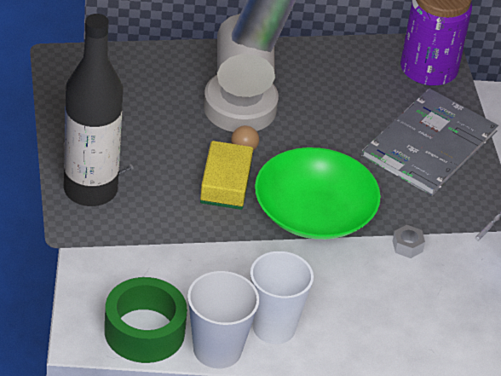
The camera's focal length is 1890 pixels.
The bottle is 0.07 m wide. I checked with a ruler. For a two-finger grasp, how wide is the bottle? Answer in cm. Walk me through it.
Actual size ~ 7.0 cm (given)
Answer: 7.0 cm
